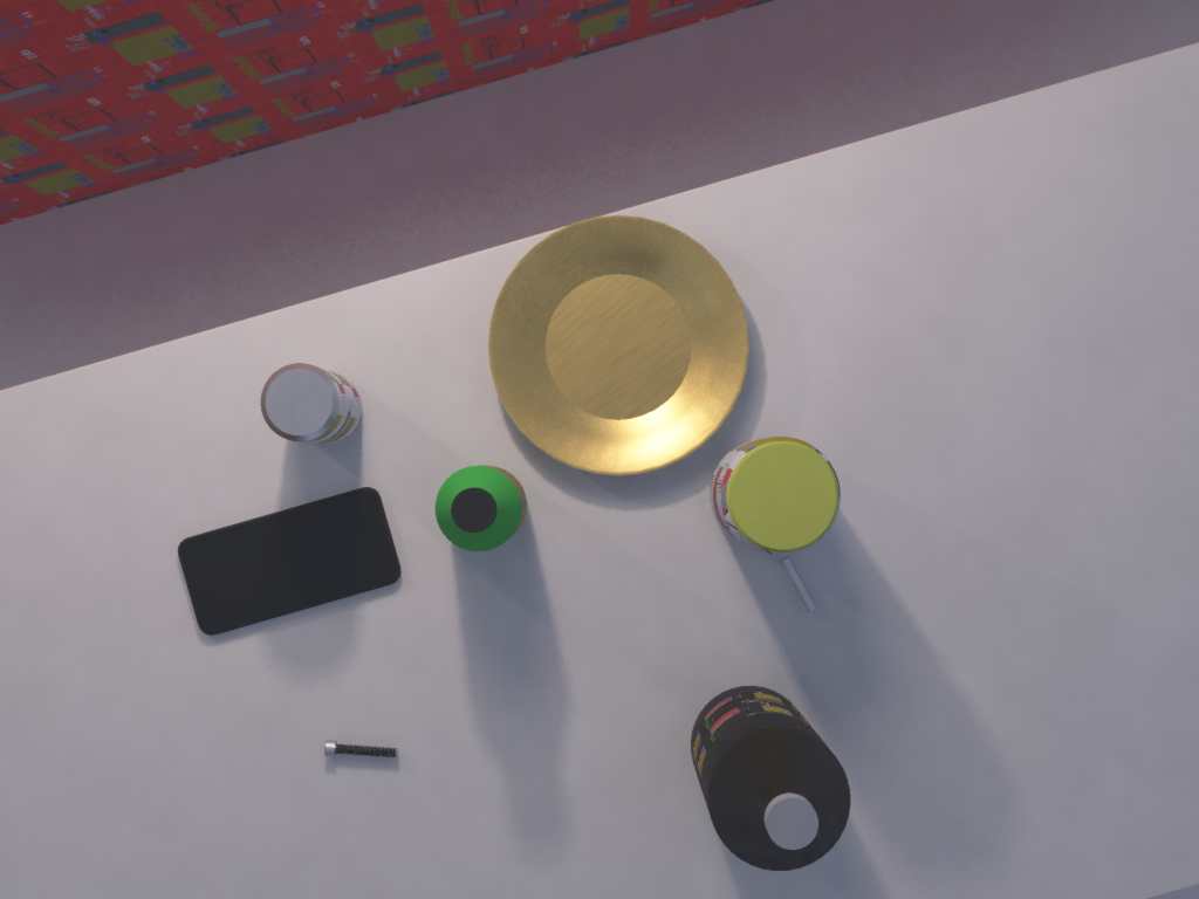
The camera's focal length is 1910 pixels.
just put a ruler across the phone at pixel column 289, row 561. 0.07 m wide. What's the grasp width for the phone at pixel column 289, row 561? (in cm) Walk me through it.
Physical size ≈ 7.0 cm, as given
There's nothing to calculate: the width is 7.0 cm.
